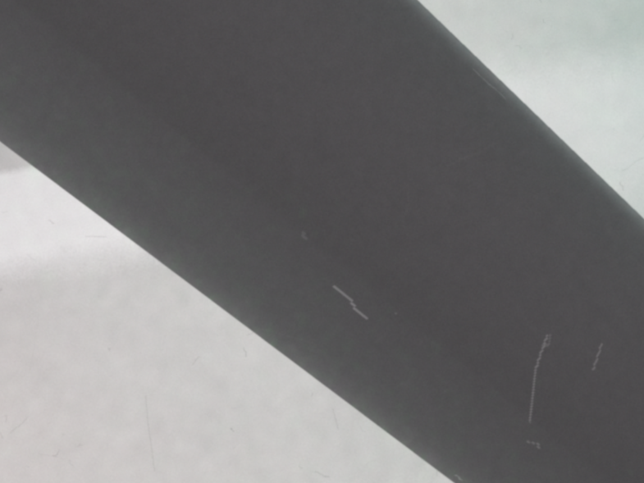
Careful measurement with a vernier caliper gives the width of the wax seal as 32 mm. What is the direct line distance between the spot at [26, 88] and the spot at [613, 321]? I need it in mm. ~84 mm.
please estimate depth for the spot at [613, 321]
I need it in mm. ~153 mm.
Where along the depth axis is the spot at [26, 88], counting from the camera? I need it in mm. ~126 mm.
